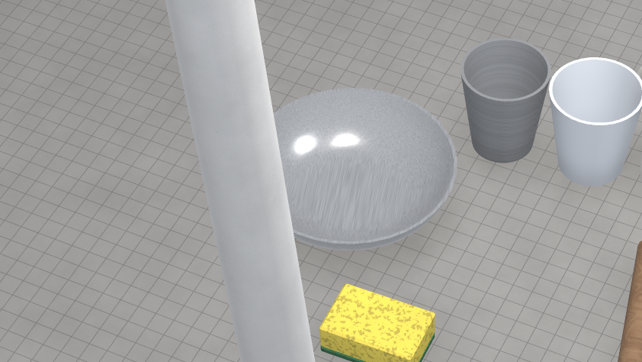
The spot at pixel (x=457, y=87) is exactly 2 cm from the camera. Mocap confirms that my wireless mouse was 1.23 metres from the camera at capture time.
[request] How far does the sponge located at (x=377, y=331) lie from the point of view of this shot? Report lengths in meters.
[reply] It's roughly 1.81 metres from the lens.
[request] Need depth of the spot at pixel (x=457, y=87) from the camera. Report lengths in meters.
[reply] About 2.05 metres, going by the photo. Is 2 cm a typo?
